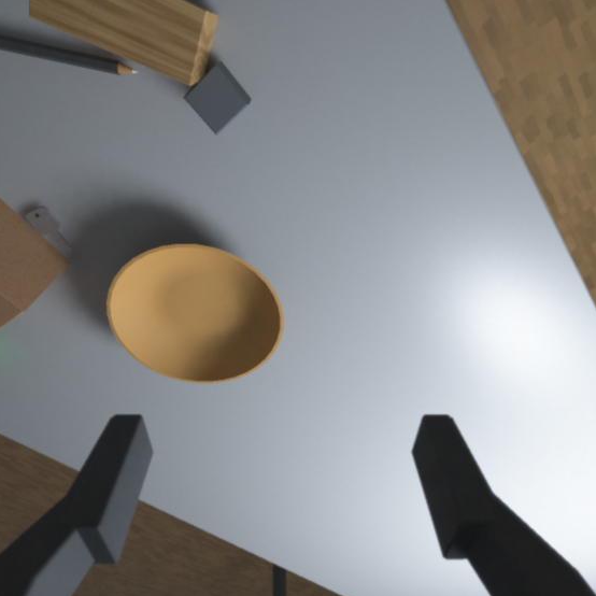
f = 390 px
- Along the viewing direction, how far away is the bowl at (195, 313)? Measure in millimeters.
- Around 376mm.
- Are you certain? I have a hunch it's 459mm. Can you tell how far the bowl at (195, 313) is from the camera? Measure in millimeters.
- Around 376mm.
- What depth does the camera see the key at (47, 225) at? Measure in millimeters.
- Around 321mm.
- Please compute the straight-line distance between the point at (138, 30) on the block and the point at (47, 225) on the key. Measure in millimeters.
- Around 183mm.
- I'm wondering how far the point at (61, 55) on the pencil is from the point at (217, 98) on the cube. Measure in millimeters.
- Around 106mm.
